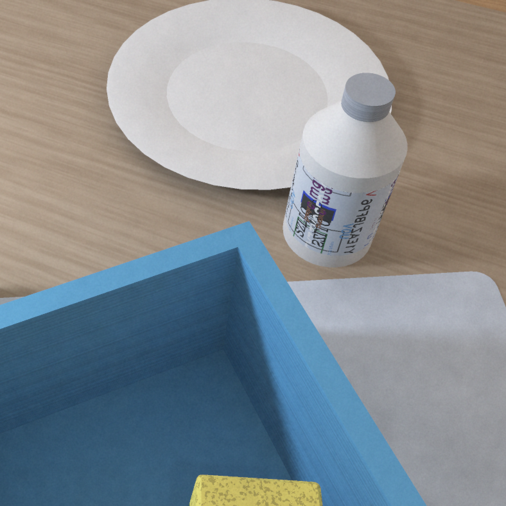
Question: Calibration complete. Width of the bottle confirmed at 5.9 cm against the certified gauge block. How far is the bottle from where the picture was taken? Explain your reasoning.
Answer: Real span = 5.9 cm (given)
Opposite edges: (298, 151), (393, 187)
Apparent span = √((393 - 298)² + (187 - 151)²) = 102 px
Focal length ≈ 710 px
Depth = focal length · real span / apparent span = 710 · 5.9 / 102 = 41.1 cm
